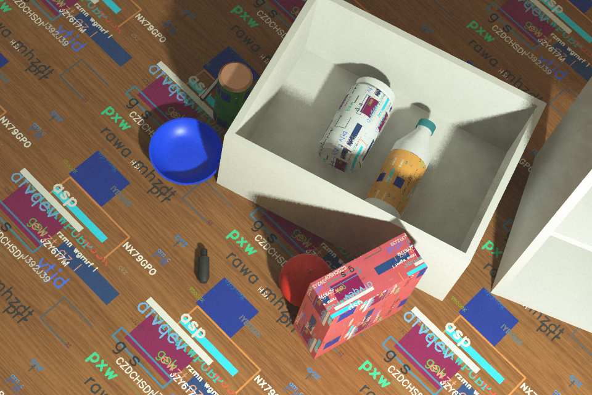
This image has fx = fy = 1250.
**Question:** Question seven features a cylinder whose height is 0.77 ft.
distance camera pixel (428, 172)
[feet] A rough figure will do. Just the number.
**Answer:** 7

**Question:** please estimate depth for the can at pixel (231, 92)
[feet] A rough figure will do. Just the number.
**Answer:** 6

